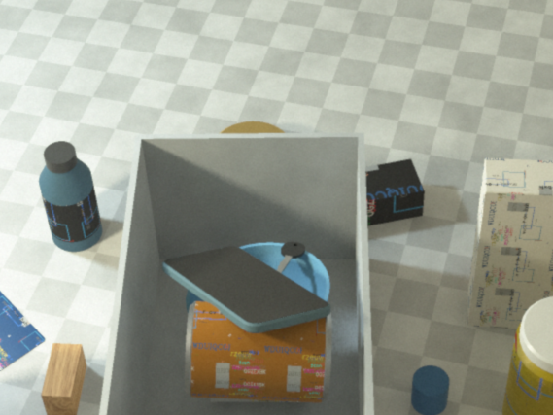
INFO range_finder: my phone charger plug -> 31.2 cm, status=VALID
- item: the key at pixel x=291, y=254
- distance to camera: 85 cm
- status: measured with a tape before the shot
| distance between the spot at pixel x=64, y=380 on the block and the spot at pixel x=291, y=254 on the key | 17.2 cm |
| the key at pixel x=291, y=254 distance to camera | 85 cm |
